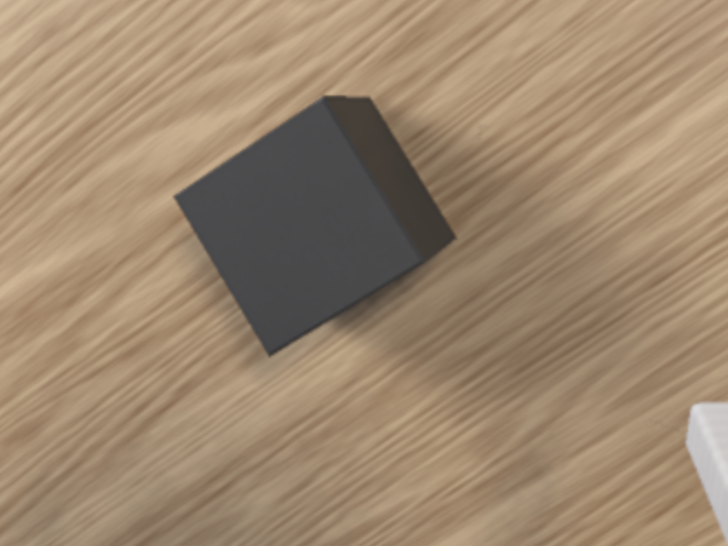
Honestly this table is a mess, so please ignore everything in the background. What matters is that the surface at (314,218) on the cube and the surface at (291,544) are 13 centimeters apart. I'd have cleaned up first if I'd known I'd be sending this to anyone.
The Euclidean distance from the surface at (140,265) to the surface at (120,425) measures 6 centimeters.
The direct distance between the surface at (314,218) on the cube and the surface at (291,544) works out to 13 centimeters.
